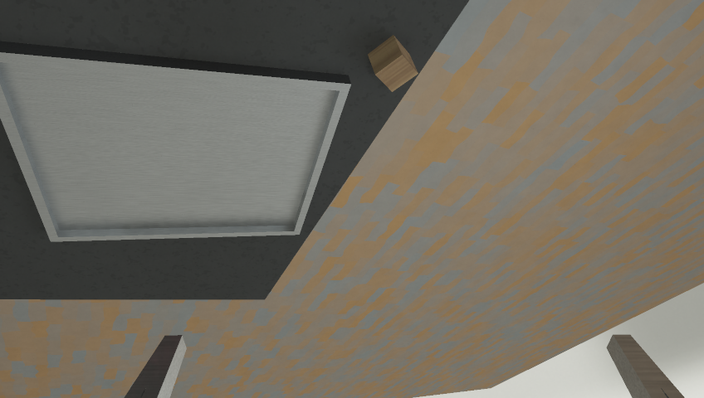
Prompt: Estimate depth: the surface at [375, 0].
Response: 32.8 centimeters

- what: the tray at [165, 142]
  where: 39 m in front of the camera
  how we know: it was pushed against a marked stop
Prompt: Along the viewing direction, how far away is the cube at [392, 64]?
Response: 34.6 centimeters

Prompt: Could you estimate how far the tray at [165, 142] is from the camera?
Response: About 39 centimeters, going by the photo. Is 39 m a typo?

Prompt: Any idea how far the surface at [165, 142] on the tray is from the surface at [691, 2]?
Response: 160.6 centimeters

